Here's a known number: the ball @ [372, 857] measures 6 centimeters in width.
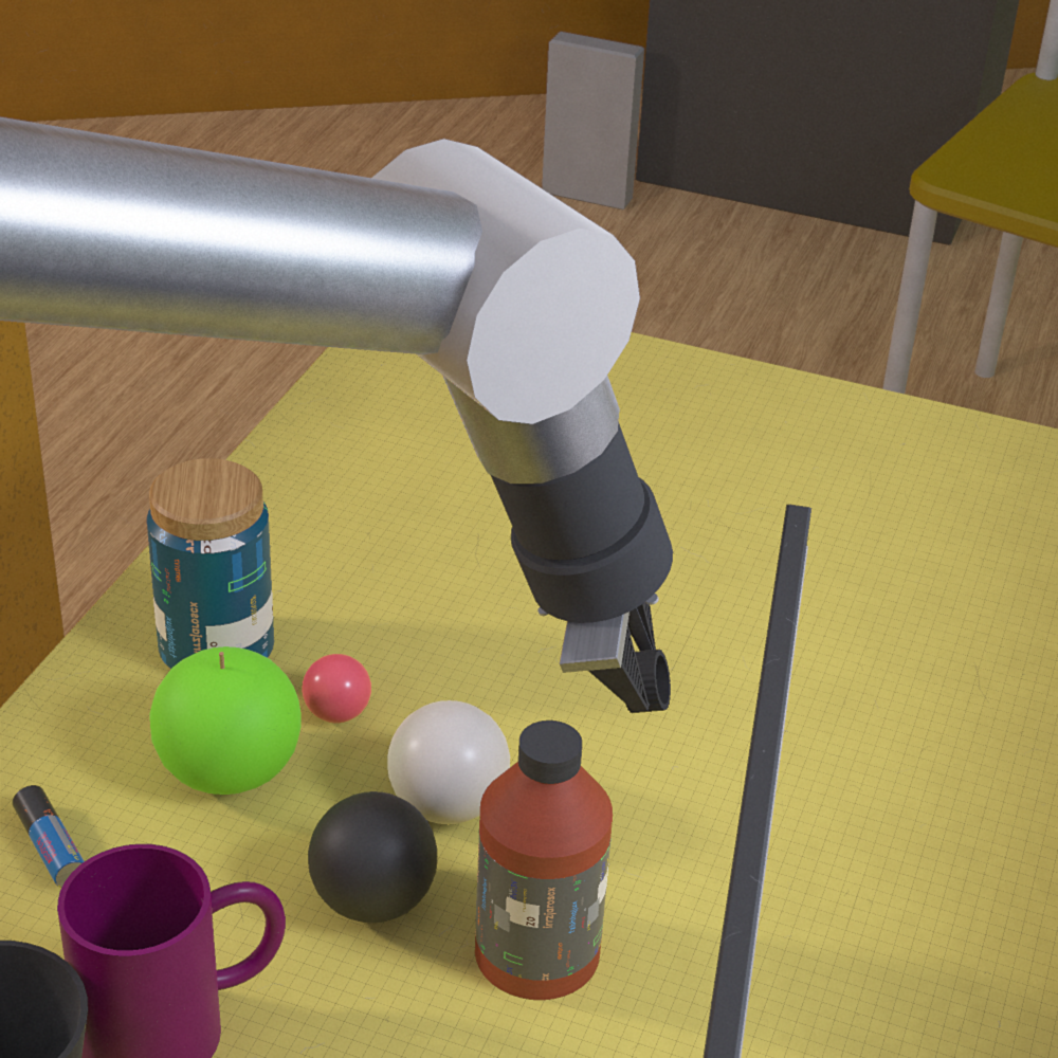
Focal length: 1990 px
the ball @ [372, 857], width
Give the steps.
Real span ≈ 6.0 cm, as given
So the width is 6.0 cm.
